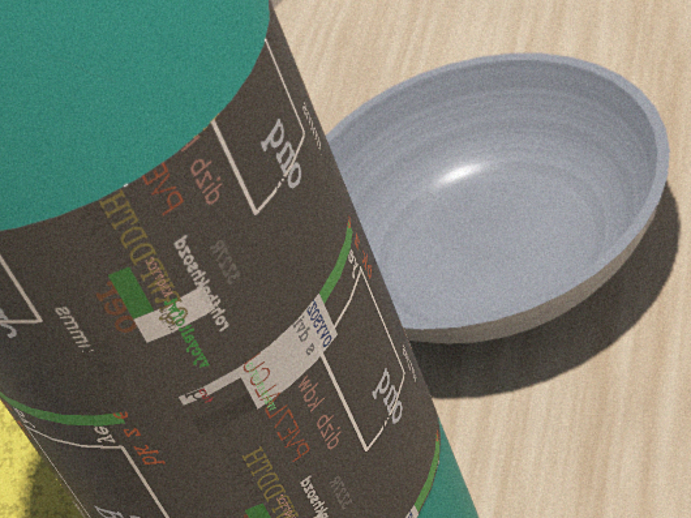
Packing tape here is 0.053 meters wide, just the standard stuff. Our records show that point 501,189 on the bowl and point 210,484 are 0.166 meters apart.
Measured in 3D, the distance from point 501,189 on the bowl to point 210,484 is 0.166 meters.
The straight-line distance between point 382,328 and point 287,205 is 0.042 meters.
